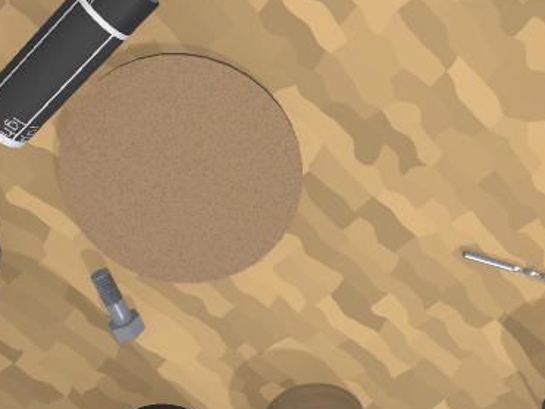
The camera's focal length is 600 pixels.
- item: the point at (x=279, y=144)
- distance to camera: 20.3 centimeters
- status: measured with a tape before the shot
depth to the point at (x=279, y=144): 20.3 centimeters
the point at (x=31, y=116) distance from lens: 18.3 centimeters
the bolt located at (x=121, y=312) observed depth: 22.2 centimeters
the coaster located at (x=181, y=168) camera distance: 20.5 centimeters
